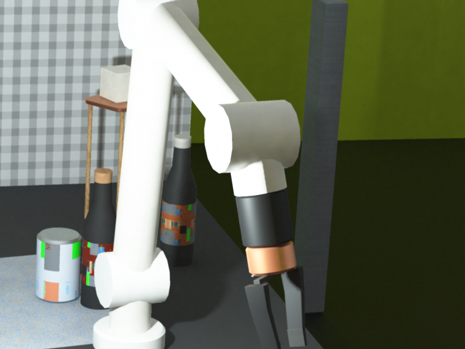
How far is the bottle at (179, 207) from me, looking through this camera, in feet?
Maybe 10.4 feet.
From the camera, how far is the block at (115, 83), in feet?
Close to 10.9 feet.
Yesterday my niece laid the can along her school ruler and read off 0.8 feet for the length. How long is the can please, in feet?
From what you told me, 0.8 feet.
